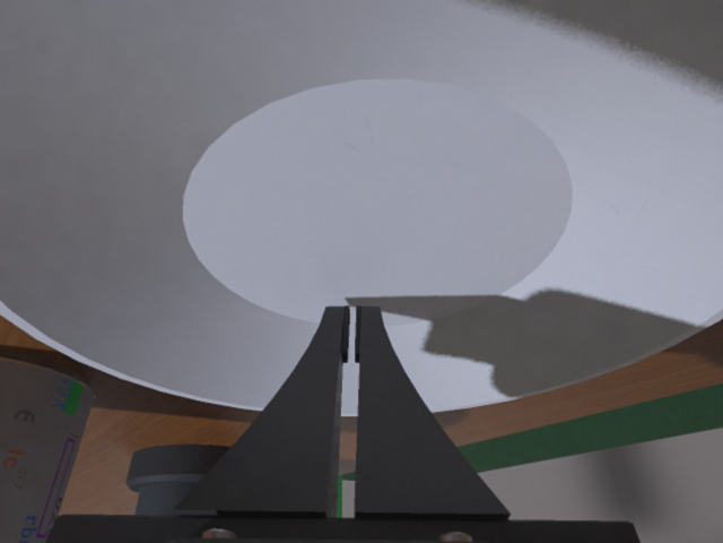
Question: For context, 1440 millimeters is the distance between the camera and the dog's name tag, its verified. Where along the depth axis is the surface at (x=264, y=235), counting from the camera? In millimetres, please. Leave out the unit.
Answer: 96

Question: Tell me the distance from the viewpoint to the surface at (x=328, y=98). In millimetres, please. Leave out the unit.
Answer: 68

